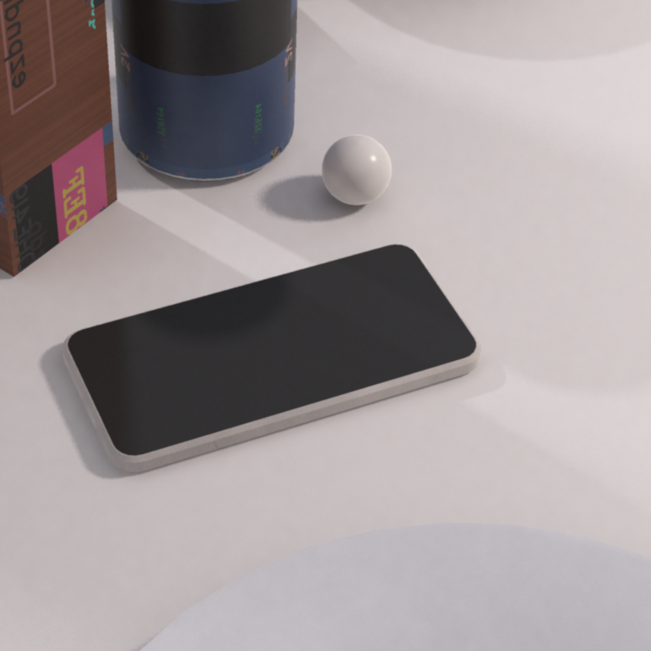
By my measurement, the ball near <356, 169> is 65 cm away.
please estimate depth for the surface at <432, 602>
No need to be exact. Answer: That's 53 cm.
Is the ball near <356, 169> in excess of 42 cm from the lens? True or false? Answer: true
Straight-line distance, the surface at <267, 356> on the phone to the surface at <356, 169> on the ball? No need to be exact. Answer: 9 cm
